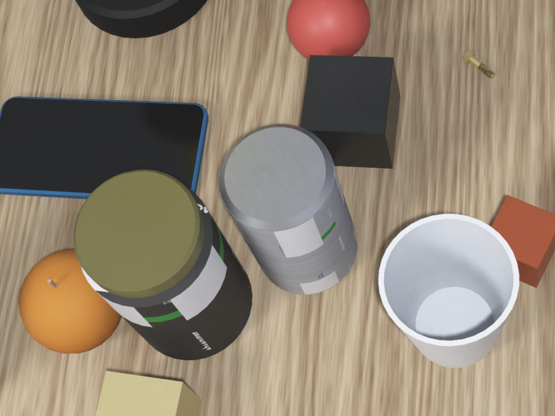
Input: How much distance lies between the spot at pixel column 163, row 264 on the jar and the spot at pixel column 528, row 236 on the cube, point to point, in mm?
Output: 226 millimeters
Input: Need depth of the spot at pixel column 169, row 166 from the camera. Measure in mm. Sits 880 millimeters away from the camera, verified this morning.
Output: 880 millimeters
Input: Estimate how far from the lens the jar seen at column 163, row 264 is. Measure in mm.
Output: 694 millimeters
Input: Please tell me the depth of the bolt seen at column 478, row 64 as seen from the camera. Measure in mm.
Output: 869 millimeters
